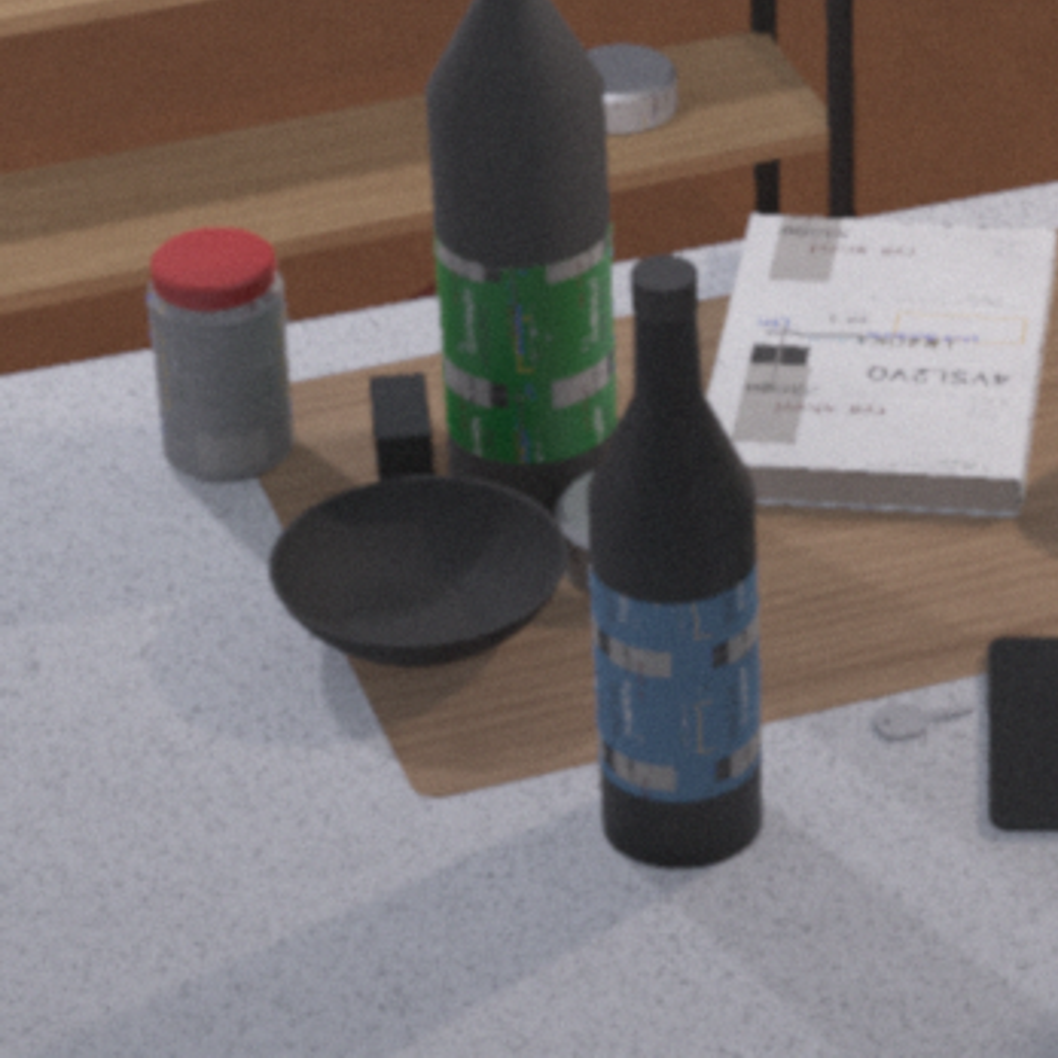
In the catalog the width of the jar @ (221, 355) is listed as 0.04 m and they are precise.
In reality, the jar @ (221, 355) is 0.04 m wide.
